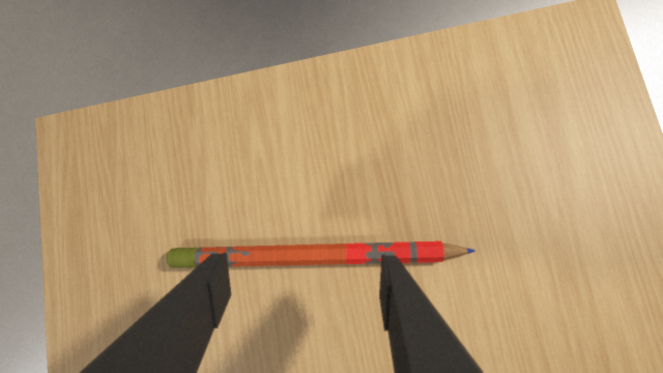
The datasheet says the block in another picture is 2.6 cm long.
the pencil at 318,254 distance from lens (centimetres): 14.8
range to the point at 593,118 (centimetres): 15.4
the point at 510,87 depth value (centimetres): 15.9
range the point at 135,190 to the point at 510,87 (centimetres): 16.7
